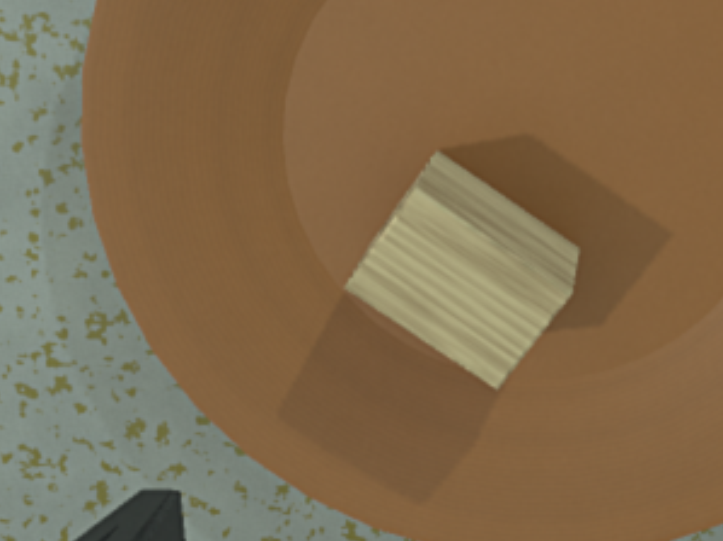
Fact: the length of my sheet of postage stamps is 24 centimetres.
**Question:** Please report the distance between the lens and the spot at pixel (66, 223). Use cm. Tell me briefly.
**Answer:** 41.2 centimetres from the camera.

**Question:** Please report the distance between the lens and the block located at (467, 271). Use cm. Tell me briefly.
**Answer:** 34.8 centimetres from the camera.

